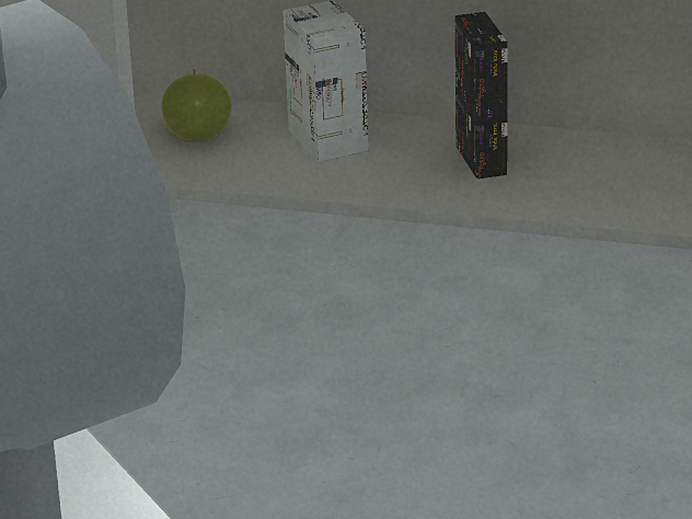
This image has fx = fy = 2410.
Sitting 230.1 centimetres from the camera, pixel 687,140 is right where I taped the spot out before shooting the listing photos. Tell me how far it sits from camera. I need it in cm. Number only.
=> 230.1
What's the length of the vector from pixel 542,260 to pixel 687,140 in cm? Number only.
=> 25.2
